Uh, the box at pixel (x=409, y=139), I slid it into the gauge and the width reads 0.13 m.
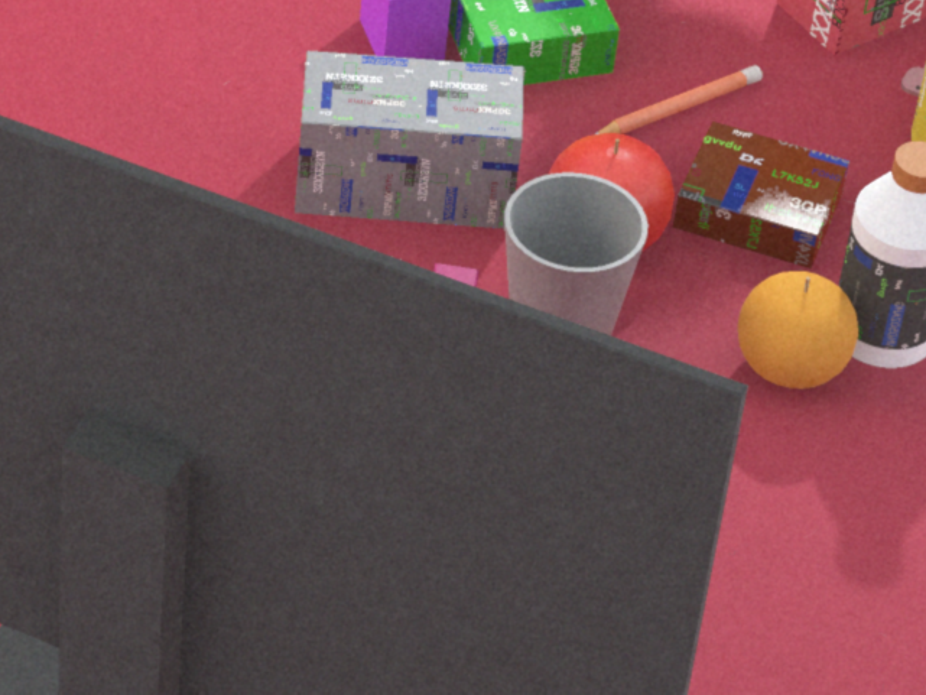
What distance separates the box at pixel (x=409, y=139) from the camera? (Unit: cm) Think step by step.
Physical span ≈ 13.0 cm (your figure)
Endpoints: (301, 132), (520, 148)
Span in the image = √((520 − 301)² + (148 − 132)²) = 220 px
Focal length ≈ 3780 px
Distance = focal length × physical span ÷ span in the image = 3780 × 13.0 ÷ 220 = 223.4 cm
